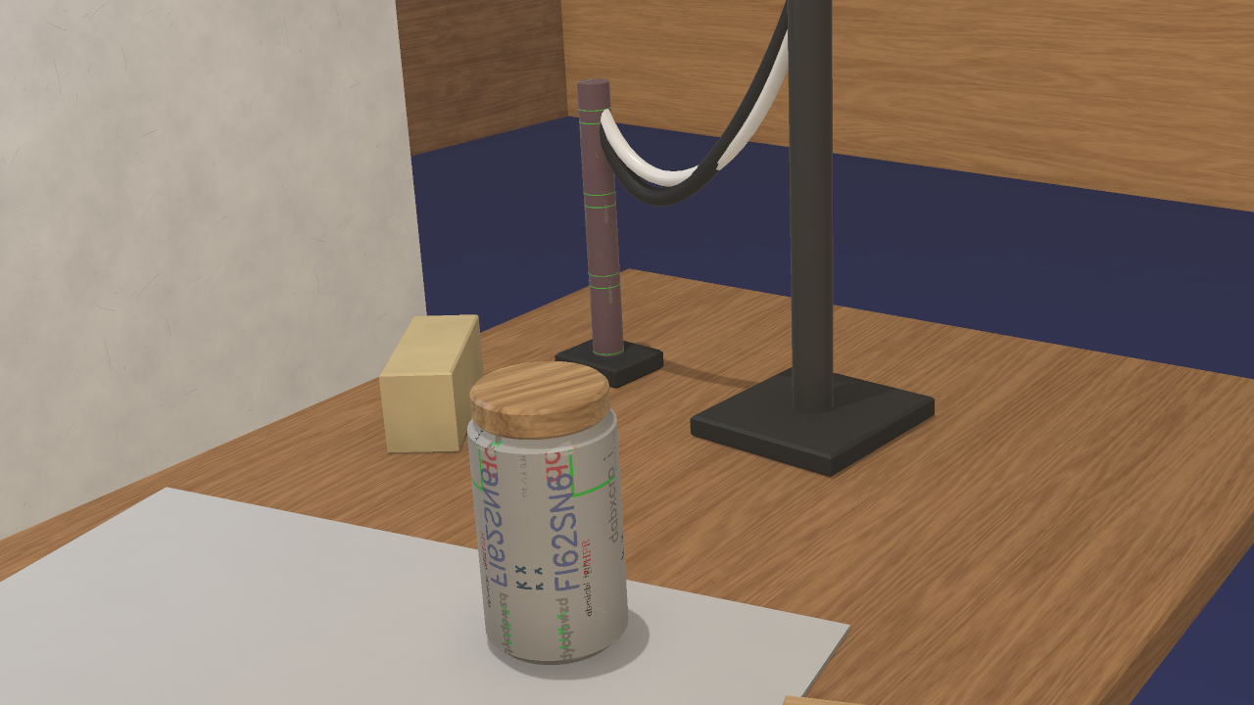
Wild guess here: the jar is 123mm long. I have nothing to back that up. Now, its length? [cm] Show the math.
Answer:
Depth: about 72.9 cm
Opposite edges: (538, 361), (555, 664)
Size in pixels = sqrt((555 - 538)^2 + (664 - 361)^2) = 303 px
Focal length: about 1520 px
Actual size = depth * size in pixels / focal length = 72.9 * 303 / 1520 = 14.5 cm
